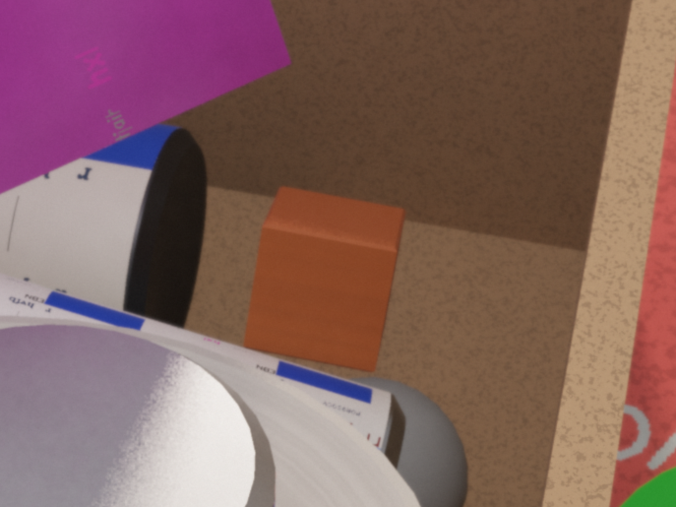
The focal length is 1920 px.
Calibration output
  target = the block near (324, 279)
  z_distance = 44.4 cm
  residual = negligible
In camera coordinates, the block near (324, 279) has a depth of 44.4 cm.
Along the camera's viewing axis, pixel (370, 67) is 56 cm out.
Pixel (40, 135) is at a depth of 43 cm.
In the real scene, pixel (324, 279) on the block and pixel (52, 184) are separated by 9.9 cm, point to point.
